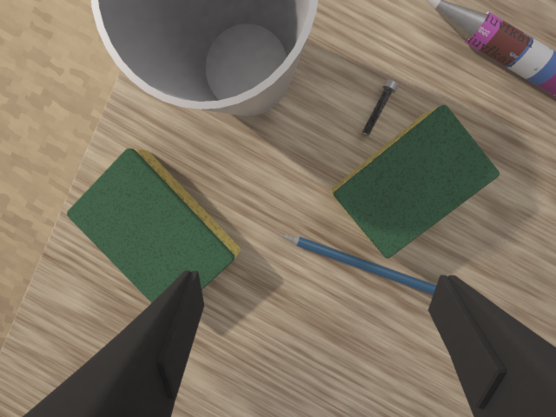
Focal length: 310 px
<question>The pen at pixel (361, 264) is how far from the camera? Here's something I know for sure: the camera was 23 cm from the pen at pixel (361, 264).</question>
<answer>23 cm.</answer>
